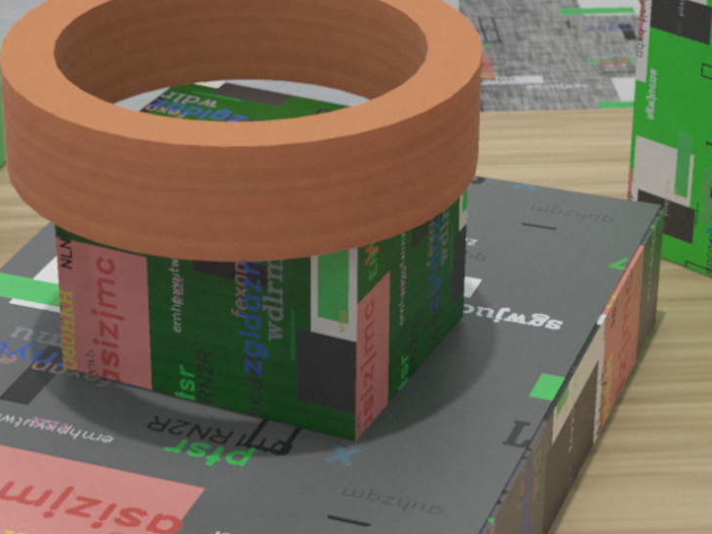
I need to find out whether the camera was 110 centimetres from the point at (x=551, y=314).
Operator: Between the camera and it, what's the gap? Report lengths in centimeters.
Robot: The point at (x=551, y=314) sits 51.7 centimeters from the camera.
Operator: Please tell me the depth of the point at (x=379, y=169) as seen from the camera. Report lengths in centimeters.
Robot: Relative to the camera, the point at (x=379, y=169) sits at a depth of 43.9 centimeters.
